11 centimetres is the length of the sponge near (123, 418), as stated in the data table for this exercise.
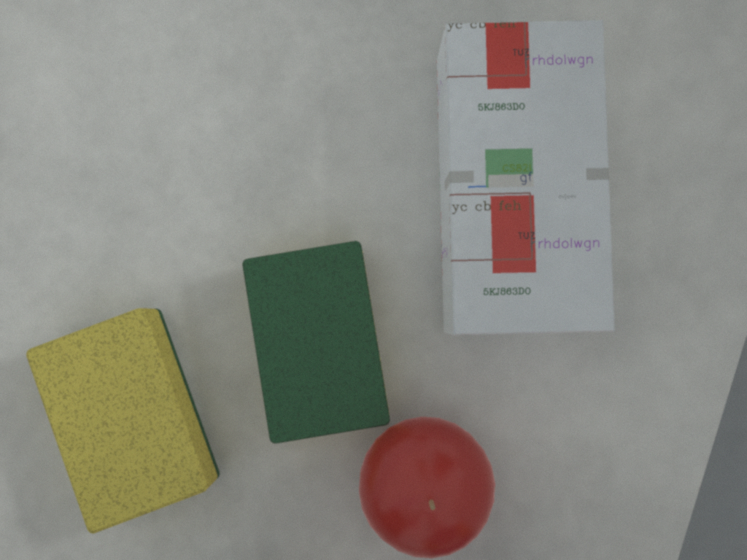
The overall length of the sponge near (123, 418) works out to 11 centimetres.
